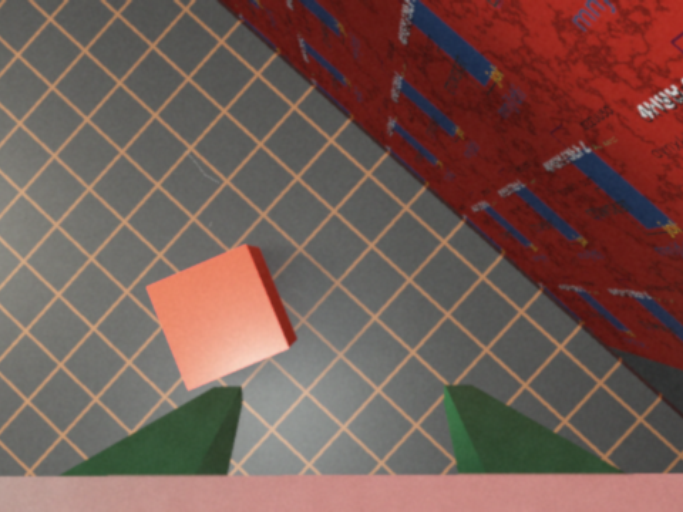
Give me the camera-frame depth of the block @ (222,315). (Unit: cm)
~20.8 cm.
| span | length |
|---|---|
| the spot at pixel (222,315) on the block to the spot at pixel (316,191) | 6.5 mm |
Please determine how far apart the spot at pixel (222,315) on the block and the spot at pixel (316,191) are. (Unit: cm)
About 6.5 cm, going by the photo. Is 6.5 mm a typo?
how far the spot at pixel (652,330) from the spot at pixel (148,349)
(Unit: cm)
~65.2 cm.
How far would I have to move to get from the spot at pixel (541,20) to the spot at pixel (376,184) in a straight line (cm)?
~18.4 cm.
